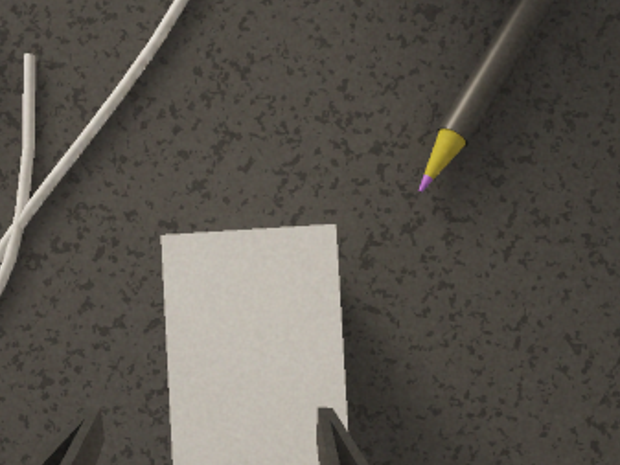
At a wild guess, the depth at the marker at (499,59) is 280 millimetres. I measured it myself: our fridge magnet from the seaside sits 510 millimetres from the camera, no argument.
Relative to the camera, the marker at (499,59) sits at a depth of 235 millimetres.
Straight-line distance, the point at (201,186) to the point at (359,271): 71 millimetres.
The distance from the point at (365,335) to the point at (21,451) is 144 millimetres.
